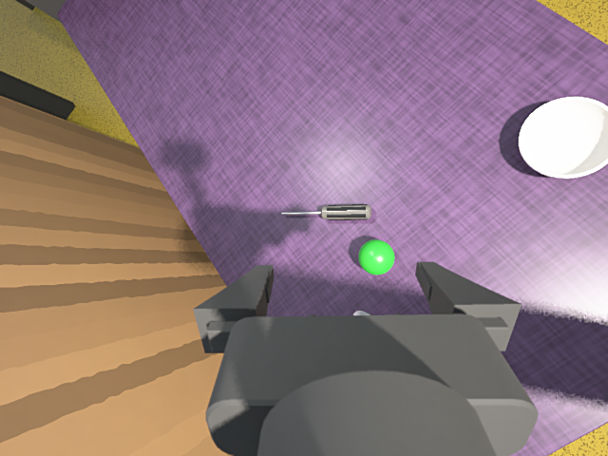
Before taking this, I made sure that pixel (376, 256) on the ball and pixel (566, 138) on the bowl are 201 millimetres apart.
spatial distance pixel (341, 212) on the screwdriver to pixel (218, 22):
352 millimetres
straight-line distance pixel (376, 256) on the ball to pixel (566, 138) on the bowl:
201 millimetres
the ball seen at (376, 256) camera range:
313 millimetres
